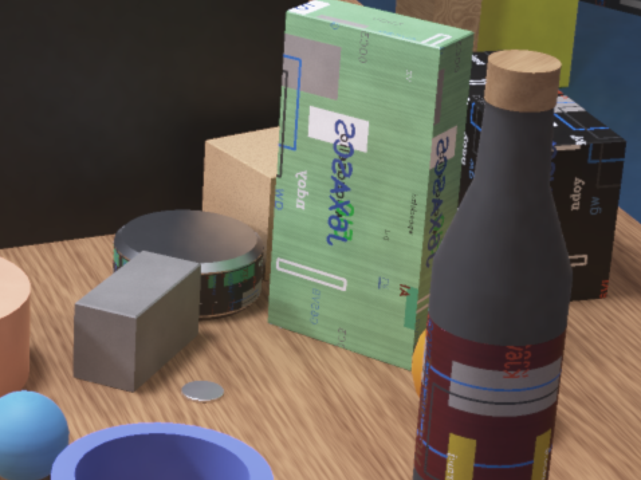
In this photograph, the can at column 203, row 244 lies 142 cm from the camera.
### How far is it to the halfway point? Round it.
71 cm.

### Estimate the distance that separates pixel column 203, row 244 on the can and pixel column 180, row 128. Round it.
Approx. 14 cm.

